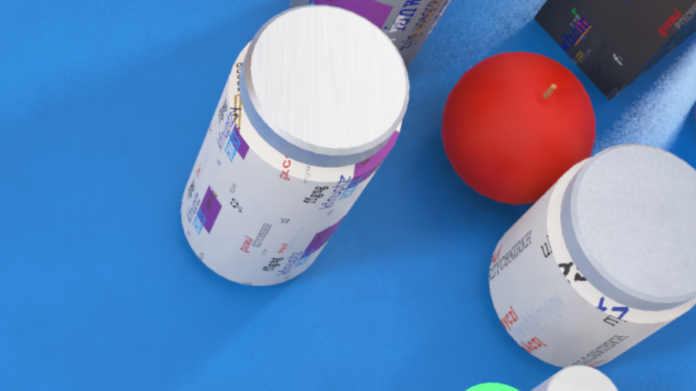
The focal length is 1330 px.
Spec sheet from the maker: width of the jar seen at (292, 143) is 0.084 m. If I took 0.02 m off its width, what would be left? 0.064 m
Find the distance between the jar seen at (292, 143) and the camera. 0.613 m
